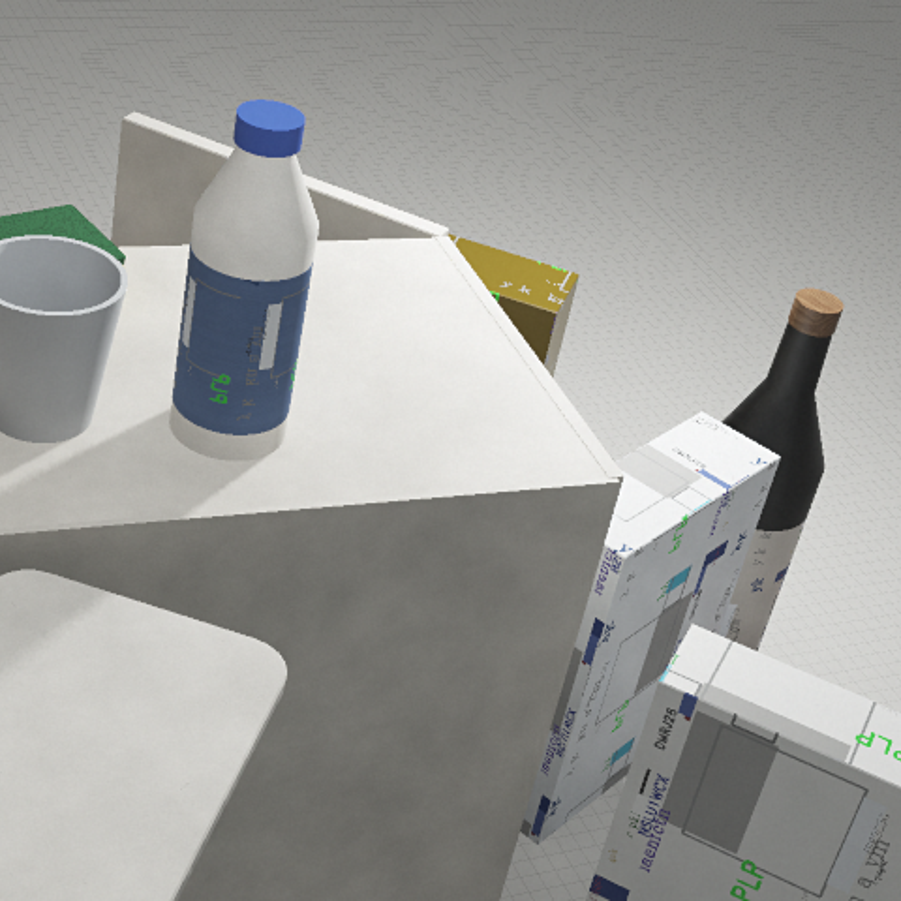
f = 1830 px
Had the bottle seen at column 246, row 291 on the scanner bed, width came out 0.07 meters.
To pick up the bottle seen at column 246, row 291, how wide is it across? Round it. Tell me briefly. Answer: 0.07 meters wide.
